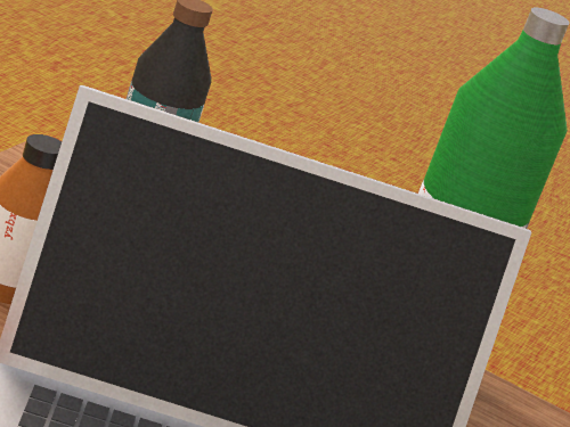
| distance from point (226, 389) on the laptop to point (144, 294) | 9 cm |
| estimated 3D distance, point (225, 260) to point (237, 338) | 6 cm |
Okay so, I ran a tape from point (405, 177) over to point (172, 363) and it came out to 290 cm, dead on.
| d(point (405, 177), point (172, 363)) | 290 cm |
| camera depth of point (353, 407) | 129 cm |
